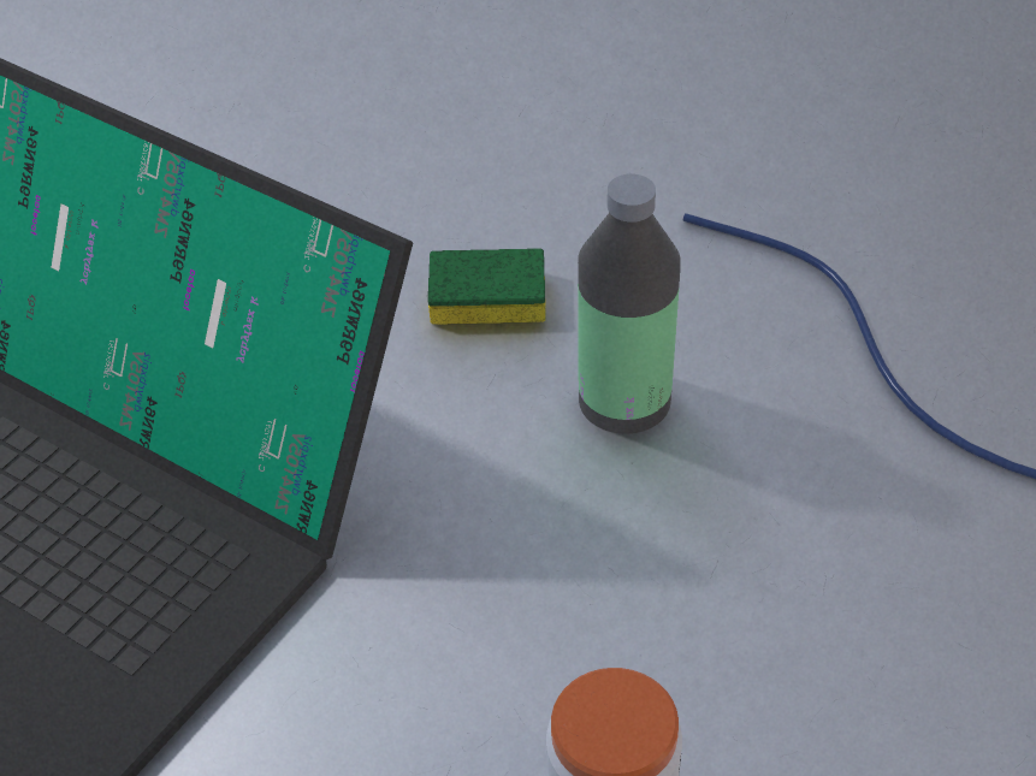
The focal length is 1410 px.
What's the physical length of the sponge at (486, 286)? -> 0.086 meters
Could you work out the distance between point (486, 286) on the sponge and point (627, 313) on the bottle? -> 0.184 meters
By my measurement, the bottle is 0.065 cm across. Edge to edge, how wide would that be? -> I think there's been a mix-up: it looks like 0.065 meters, not 0.065 cm.
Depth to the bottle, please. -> 0.909 meters
